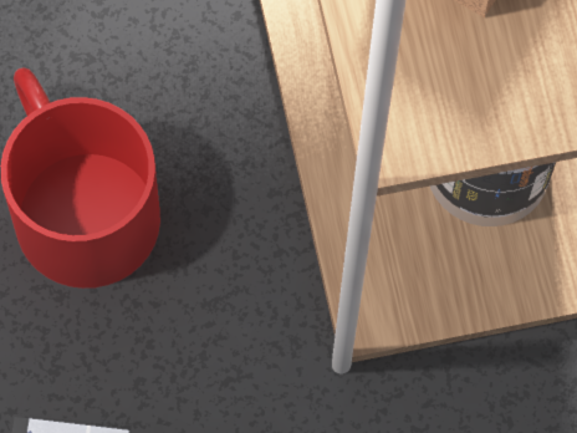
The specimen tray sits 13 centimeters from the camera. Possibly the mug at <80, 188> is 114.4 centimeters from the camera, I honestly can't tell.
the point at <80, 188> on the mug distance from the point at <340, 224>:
14.2 centimeters.
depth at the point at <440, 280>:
121.9 centimeters.
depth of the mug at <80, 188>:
124 centimeters.
